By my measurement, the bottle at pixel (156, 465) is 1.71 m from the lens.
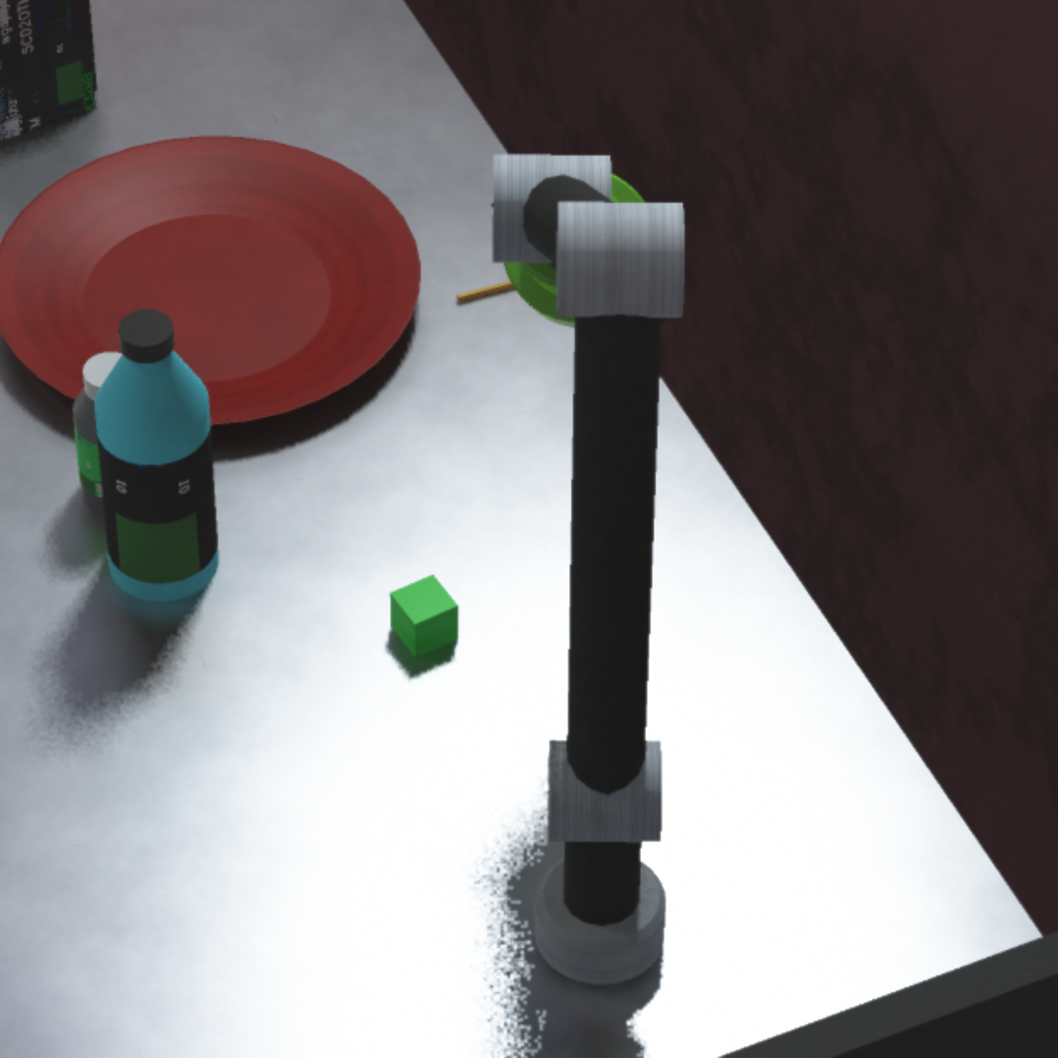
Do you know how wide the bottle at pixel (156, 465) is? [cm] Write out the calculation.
Depth ≈ 171.0 cm (from the question)
Edge pixels: (100, 459), (211, 451)
Apparent size = sqrt((211 - 100)^2 + (459 - 451)^2) = 111 px
Focal length ≈ 3990 px
Physical size = depth * apparent size / focal length = 171.0 * 111 / 3990 = 4.8 cm
